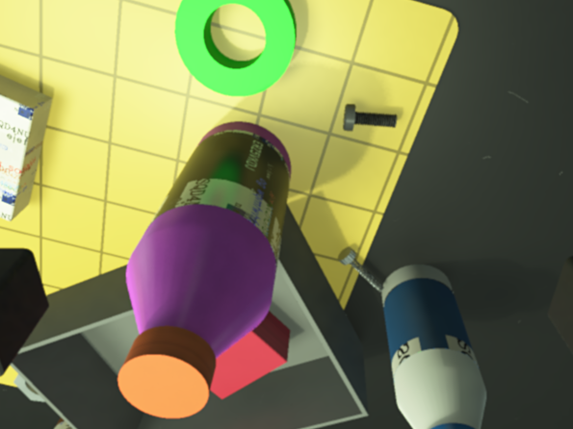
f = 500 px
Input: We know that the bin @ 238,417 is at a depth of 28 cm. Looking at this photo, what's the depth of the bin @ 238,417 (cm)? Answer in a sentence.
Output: The stated value is 28 cm.
